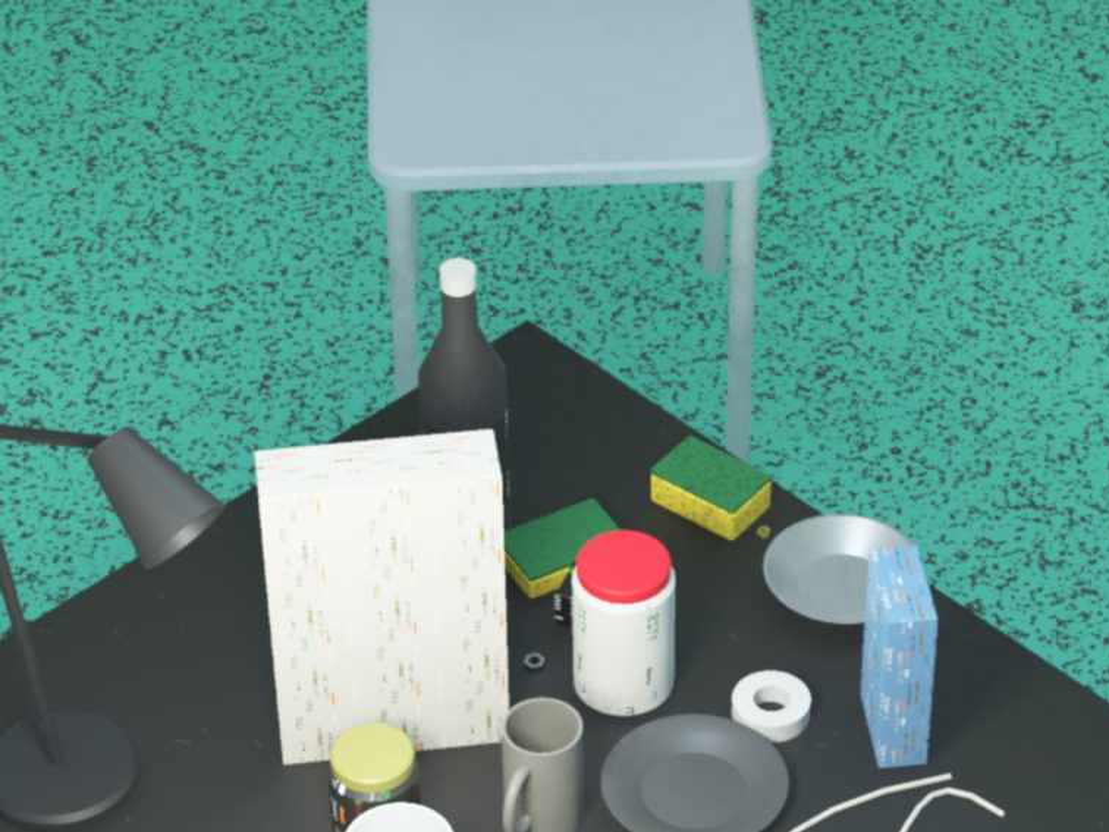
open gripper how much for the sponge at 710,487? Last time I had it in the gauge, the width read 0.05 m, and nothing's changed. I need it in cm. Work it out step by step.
Physical span = 5.0 cm (given)
So the width is 5.0 cm.
